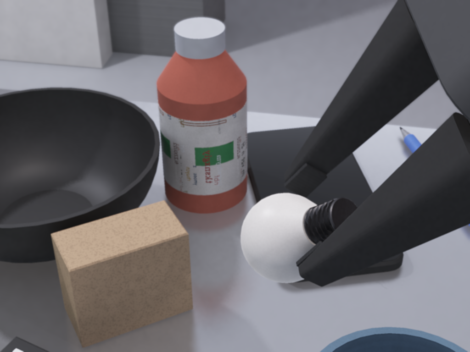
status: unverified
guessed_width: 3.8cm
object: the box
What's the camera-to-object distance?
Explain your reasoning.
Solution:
Physical size ≈ 7.2 cm
Opposite edges: (62, 292), (189, 254)
Apparent size = √((189 - 62)² + (292 - 254)²) = 133 px
Focal length ≈ 790 px
Depth = focal length × physical size / apparent size = 790 × 7.2 / 133 = 42.8 cm
